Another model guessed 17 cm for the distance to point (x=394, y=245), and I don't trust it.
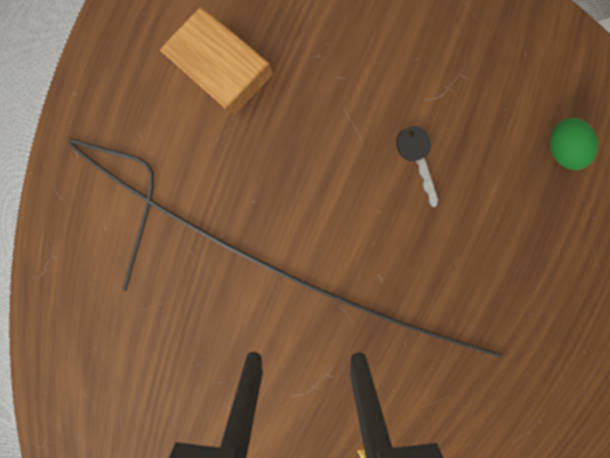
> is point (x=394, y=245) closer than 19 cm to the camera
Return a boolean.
False
